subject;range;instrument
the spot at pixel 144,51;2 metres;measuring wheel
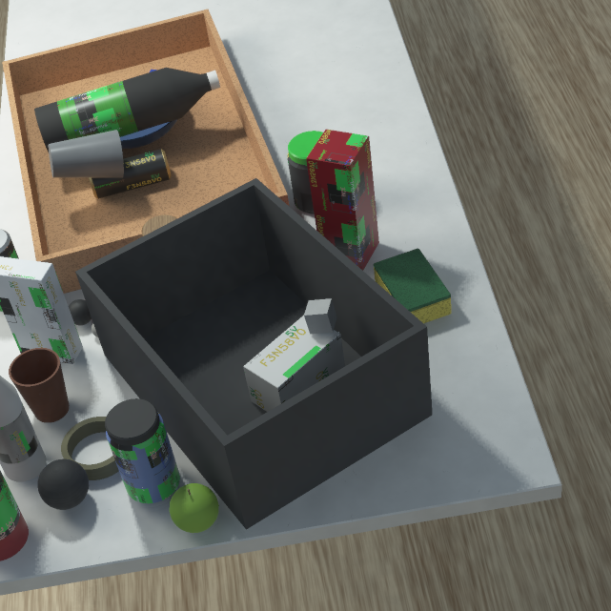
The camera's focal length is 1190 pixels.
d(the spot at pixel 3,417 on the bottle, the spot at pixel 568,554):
1.02 metres
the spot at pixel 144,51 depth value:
2 metres
